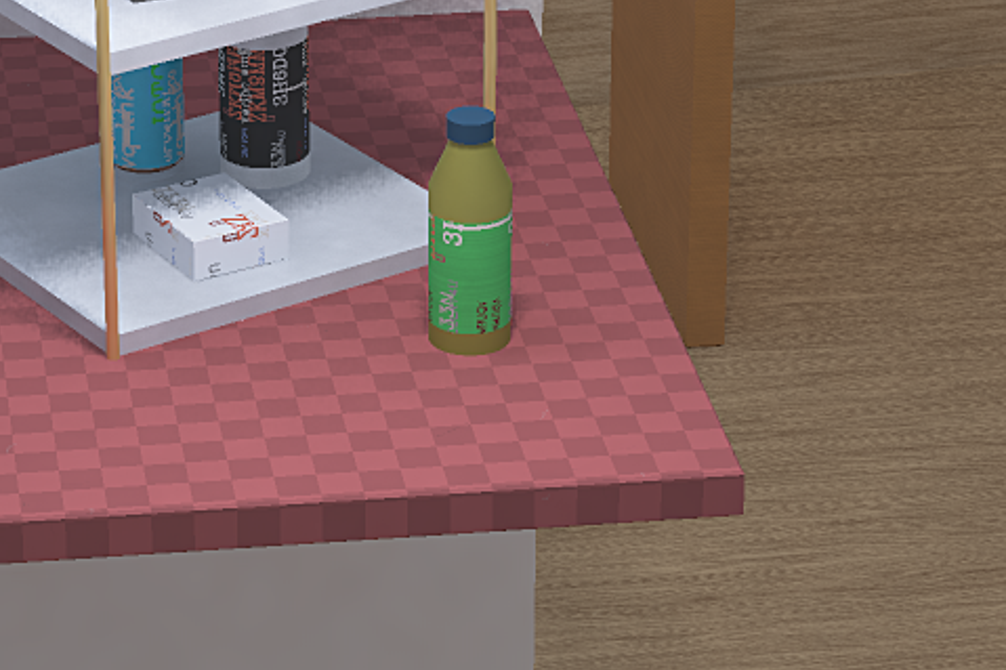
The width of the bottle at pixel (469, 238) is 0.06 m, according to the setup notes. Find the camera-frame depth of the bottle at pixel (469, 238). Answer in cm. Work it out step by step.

True size ~ 6.0 cm (from the question)
Edge pixels: (429, 229), (511, 229)
Apparent size = 511 - 429 = 82 px
Focal length ~ 4070 px
Depth = focal length * true size / apparent size = 4070 * 6.0 / 82 = 297.8 cm
